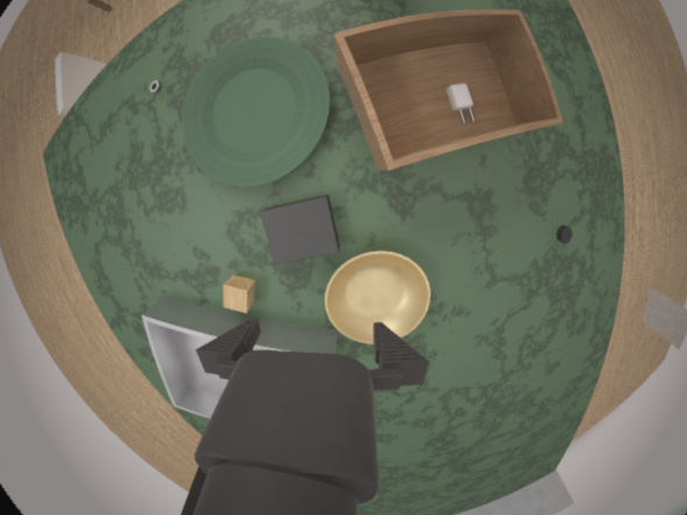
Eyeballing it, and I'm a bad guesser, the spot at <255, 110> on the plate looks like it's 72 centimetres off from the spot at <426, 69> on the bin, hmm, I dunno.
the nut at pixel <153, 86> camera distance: 23.8 centimetres
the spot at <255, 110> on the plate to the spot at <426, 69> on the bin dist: 20.2 centimetres
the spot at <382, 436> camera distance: 44.9 centimetres
